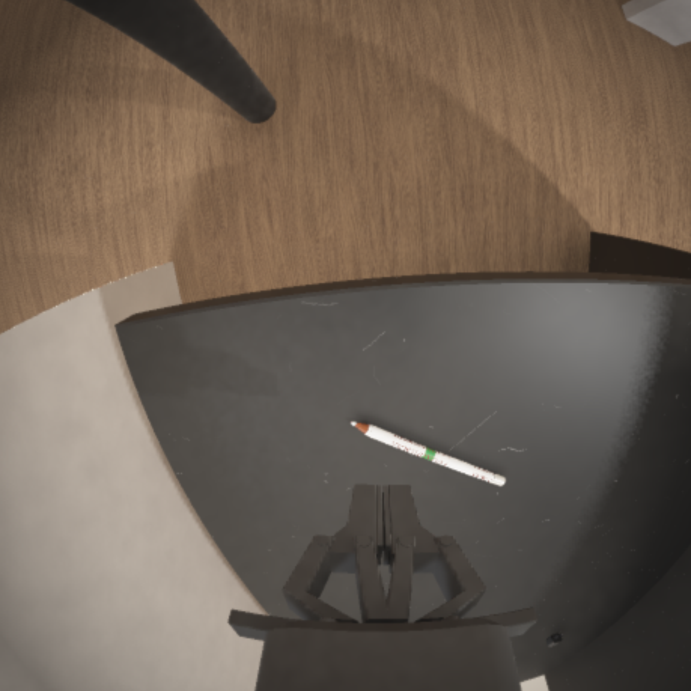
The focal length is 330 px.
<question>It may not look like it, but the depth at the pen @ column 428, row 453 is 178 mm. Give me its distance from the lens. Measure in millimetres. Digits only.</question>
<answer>178</answer>
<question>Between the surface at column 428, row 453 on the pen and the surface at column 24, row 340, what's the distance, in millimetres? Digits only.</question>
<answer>484</answer>
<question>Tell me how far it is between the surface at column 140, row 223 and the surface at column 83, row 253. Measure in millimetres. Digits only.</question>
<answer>221</answer>
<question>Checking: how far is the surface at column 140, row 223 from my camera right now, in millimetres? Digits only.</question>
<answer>658</answer>
